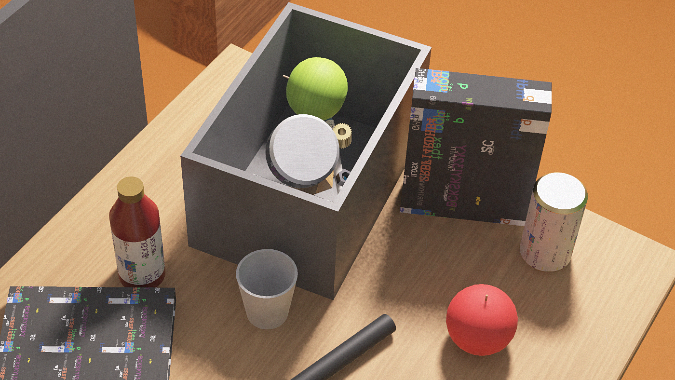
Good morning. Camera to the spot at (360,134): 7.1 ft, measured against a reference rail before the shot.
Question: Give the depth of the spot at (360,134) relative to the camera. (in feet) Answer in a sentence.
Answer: In camera coordinates, the spot at (360,134) has a depth of 7.1 ft.

